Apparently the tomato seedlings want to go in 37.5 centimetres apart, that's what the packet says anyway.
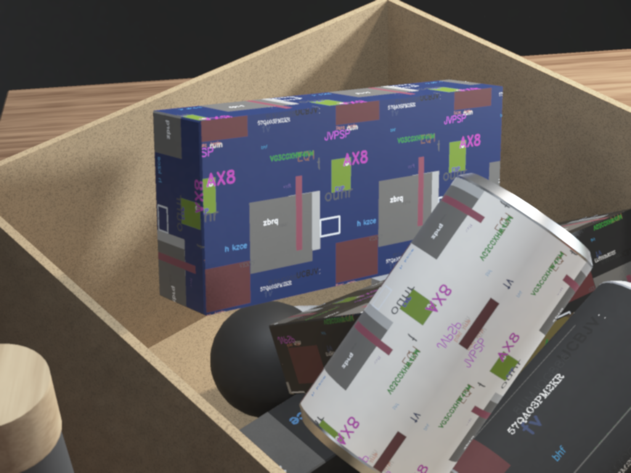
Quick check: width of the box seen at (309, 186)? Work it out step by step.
Depth ≈ 56.3 cm
Edge pixels: (321, 93), (341, 284)
Size in the image = sqrt((341 - 321)^2 + (284 - 93)^2) = 192 px
Focal length ≈ 1190 px
Actual size = depth * size in the image / focal length = 56.3 * 192 / 1190 = 9.1 cm
